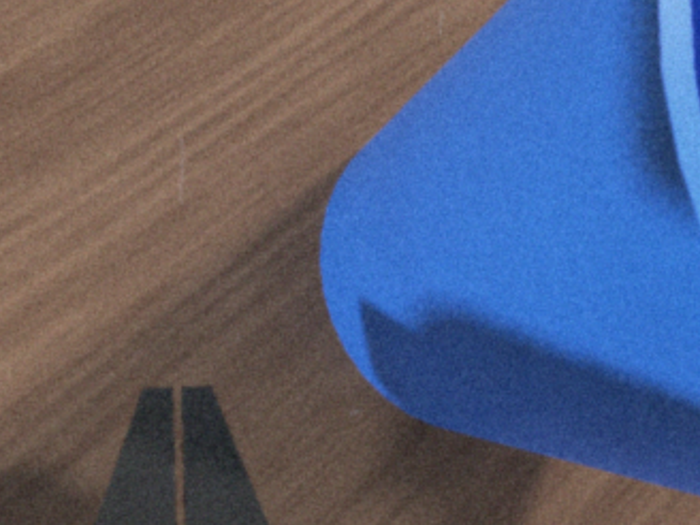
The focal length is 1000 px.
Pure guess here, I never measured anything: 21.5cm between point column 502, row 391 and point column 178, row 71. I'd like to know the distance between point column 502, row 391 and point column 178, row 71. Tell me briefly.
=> Just about 7.6cm.
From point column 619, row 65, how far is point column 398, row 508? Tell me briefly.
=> Somewhere around 10cm.
